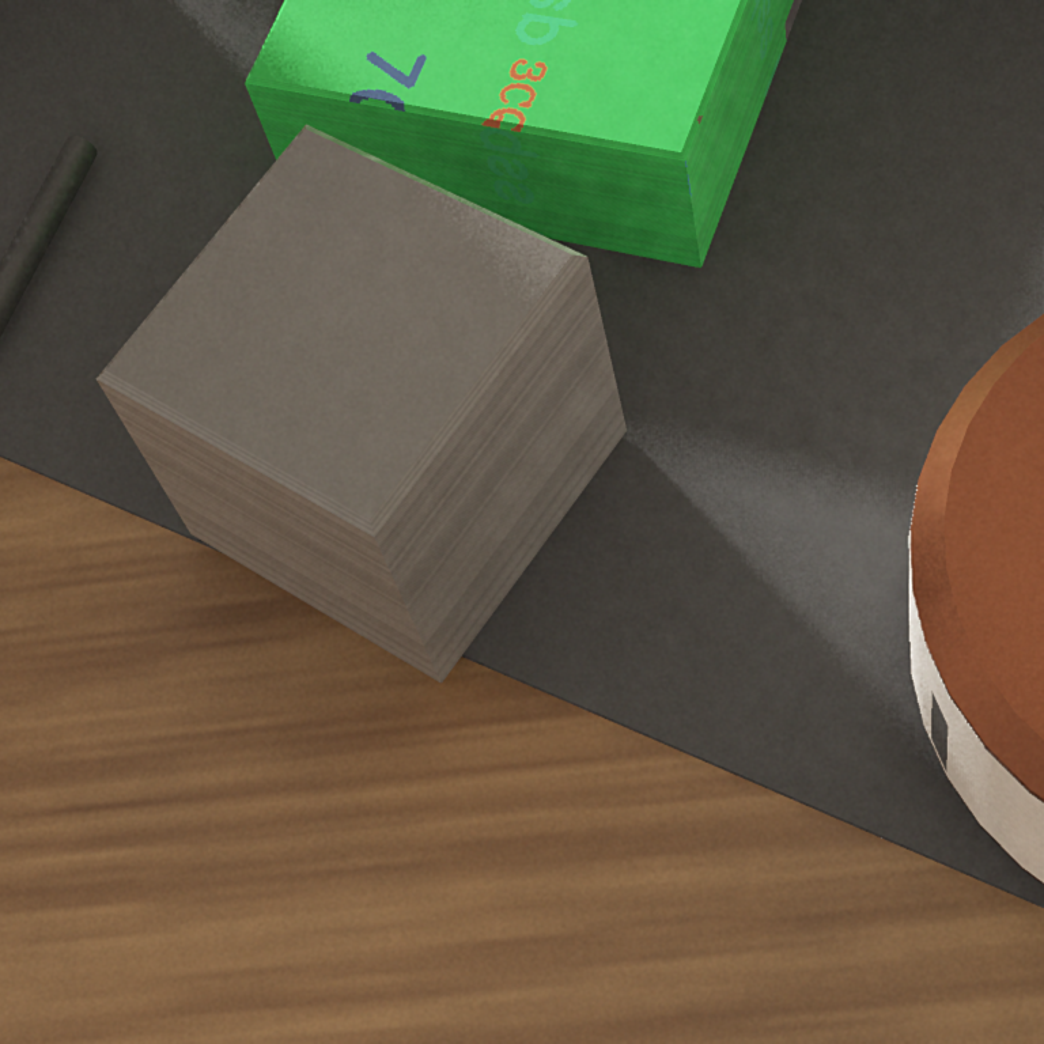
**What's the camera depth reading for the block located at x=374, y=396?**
Roughly 10.9 in from the viewpoint.

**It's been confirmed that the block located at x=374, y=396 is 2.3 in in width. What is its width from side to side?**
2.3 in

